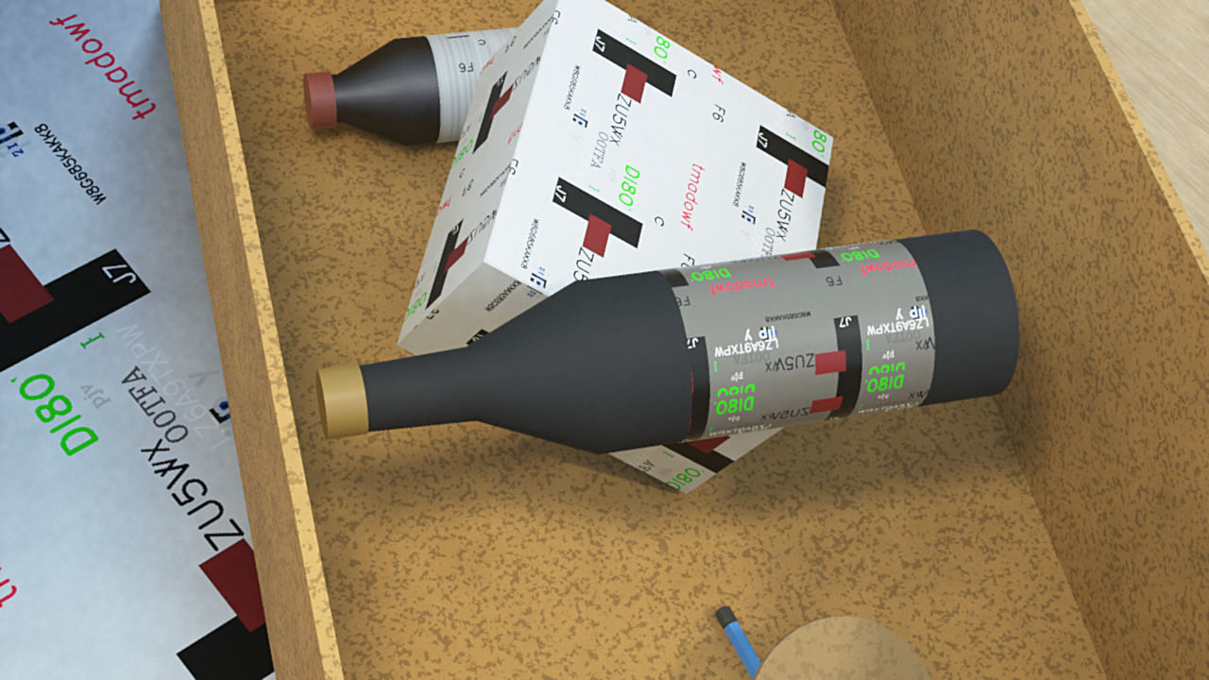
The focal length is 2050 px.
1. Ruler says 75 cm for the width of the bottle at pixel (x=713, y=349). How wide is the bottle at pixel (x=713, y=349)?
That 75 cm doesn't fit this picture. I'd estimate 75 millimeters.
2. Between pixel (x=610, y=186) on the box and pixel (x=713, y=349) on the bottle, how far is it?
136 millimeters.
